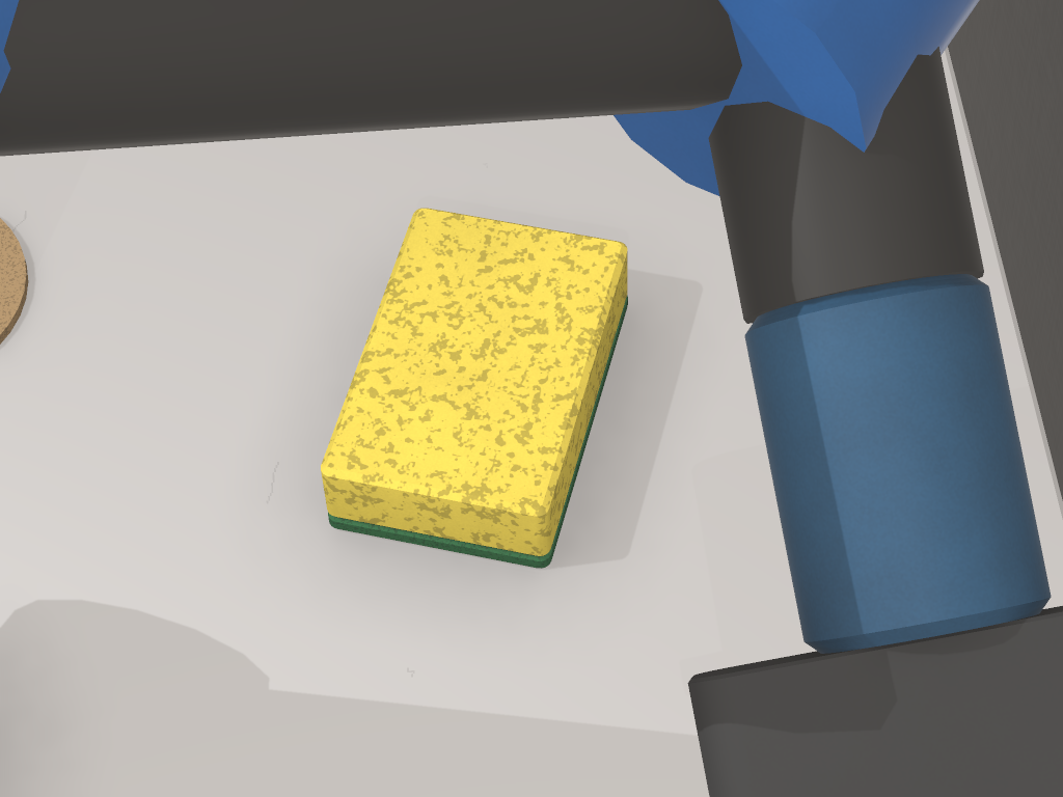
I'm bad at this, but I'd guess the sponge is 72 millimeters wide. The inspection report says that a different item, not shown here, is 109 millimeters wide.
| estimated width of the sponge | 77 millimeters. |
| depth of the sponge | 875 millimeters. |
